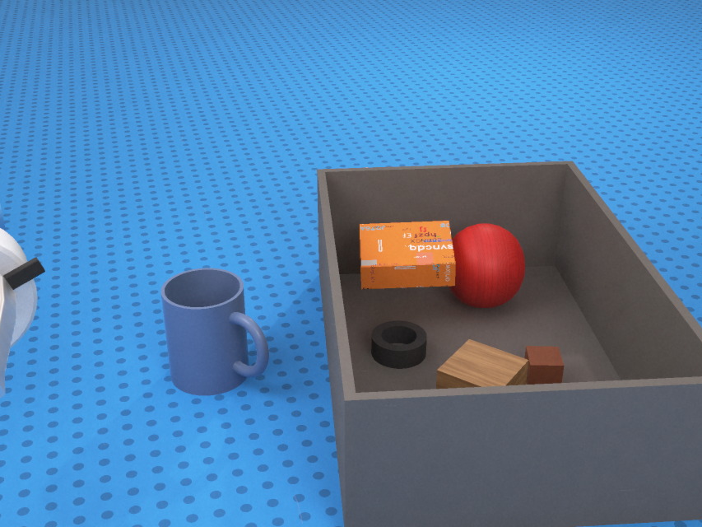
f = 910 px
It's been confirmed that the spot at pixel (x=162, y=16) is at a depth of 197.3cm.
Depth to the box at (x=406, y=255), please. It's 83.1cm away.
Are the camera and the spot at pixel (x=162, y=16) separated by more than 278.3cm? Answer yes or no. No
